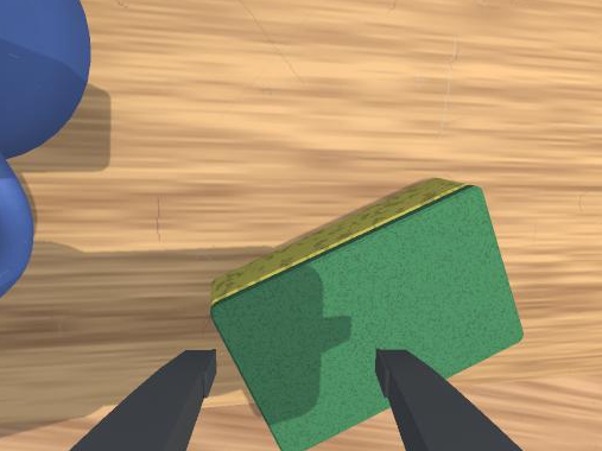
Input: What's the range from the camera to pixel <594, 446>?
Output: The camera is 25 cm from pixel <594, 446>.
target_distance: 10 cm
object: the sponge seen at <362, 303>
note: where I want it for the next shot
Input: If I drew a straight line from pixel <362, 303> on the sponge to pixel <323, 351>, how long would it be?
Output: The distance is about 2.4 cm.
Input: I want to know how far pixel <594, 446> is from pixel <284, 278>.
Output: About 23 cm apart.
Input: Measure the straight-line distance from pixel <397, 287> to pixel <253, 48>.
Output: Around 10.8 cm.
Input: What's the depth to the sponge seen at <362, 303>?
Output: Roughly 16.1 cm from the viewpoint.
